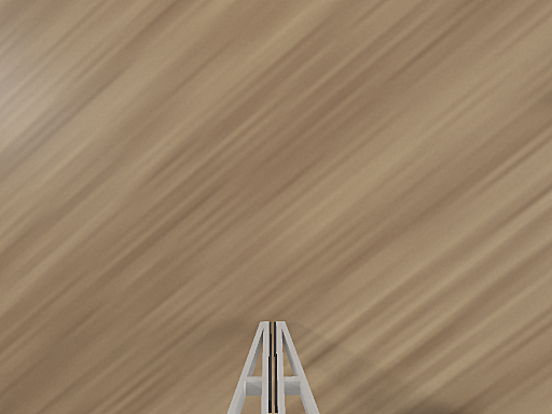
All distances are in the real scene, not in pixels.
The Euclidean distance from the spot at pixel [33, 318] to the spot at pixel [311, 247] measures 95 mm.
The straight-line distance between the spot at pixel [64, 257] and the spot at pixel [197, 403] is 65 mm.
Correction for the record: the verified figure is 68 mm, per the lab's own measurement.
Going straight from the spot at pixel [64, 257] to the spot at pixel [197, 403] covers 68 mm.
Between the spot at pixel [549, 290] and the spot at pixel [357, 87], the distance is 86 mm.
